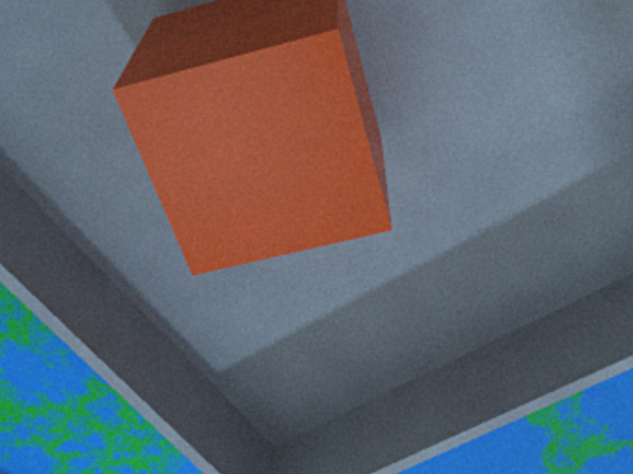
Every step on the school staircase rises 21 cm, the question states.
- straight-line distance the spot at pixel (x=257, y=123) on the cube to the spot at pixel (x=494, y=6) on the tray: 9 cm
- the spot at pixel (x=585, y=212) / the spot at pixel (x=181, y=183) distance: 15 cm
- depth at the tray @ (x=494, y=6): 26 cm
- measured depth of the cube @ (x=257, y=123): 22 cm
